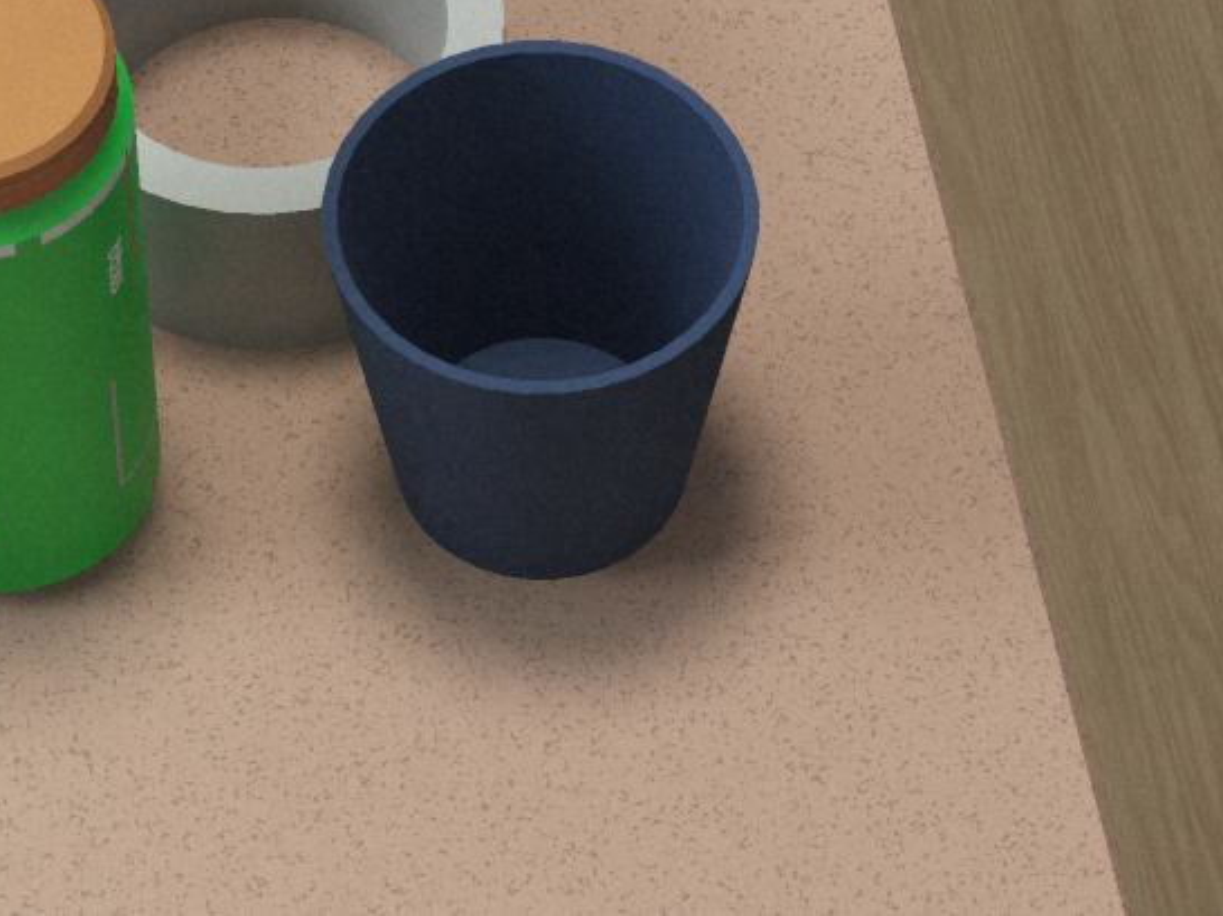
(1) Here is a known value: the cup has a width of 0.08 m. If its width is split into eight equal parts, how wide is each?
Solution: 0.01 m
